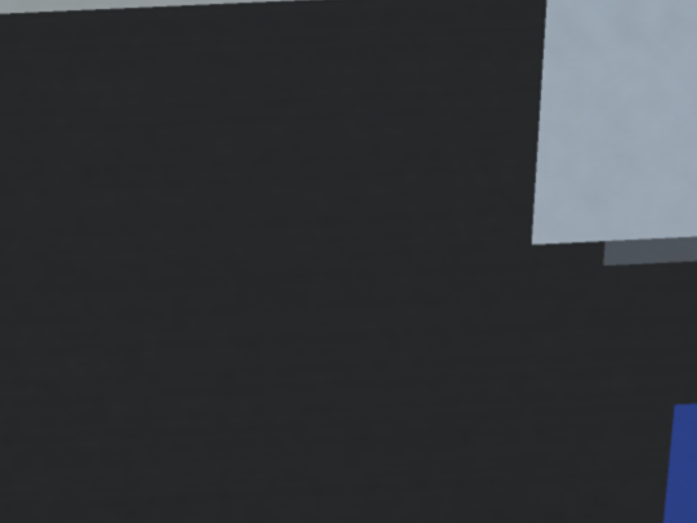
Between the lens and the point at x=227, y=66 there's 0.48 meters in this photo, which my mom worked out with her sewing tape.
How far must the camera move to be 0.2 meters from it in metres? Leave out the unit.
0.28
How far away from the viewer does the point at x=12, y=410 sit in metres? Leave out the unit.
0.511
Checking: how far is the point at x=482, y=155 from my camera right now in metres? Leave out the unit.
0.492
